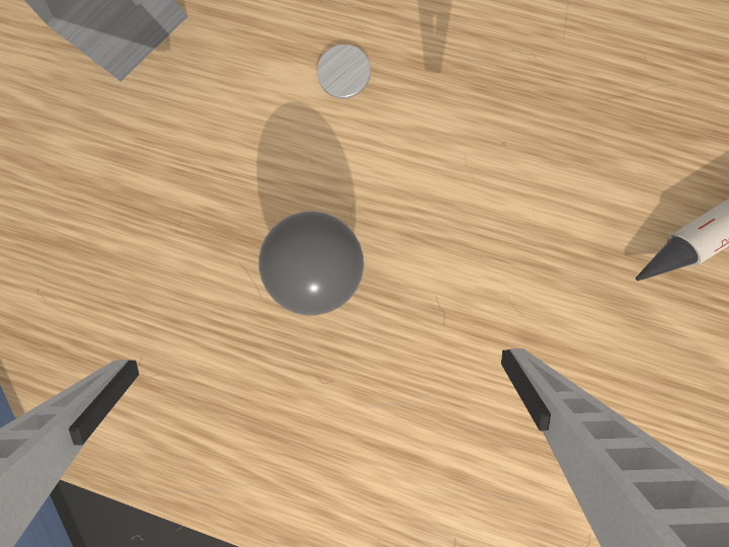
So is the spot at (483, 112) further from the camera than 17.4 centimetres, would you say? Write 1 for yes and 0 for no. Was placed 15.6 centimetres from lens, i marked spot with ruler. 0
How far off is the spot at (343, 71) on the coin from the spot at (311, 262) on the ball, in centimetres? It comes to 7.8 centimetres.
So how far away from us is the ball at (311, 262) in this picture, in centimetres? That's 12.4 centimetres.
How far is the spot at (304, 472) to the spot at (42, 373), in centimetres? It comes to 10.5 centimetres.
